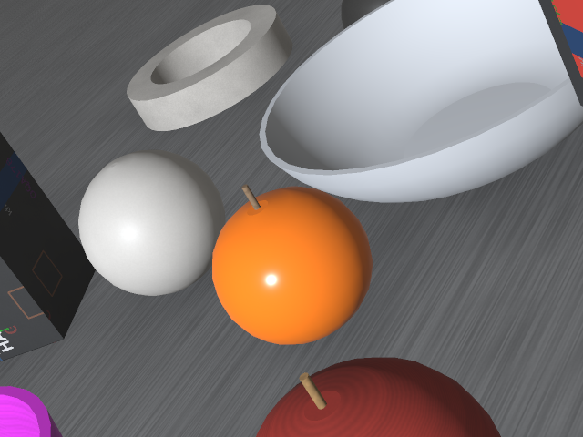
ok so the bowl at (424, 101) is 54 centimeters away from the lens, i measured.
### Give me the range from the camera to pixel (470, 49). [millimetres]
543 mm

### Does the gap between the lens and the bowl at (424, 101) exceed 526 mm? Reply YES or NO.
YES

